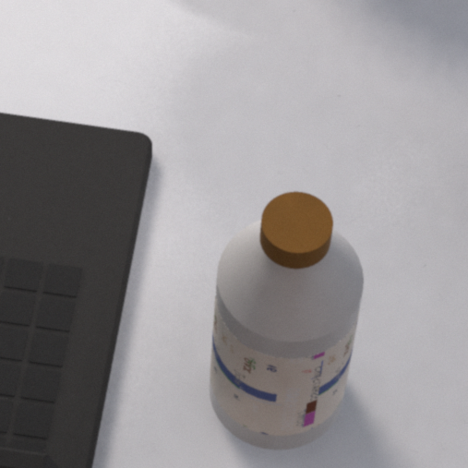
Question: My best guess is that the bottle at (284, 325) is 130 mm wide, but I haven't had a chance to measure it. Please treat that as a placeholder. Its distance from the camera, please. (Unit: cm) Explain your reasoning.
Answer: True size ≈ 6.2 cm
Endpoints: (214, 311), (356, 329)
Size in pixels = √((356 - 214)² + (329 - 311)²) = 143 px
Focal length ≈ 2320 px
Depth = focal length × true size / size in pixels = 2320 × 6.2 / 143 = 100.6 cm
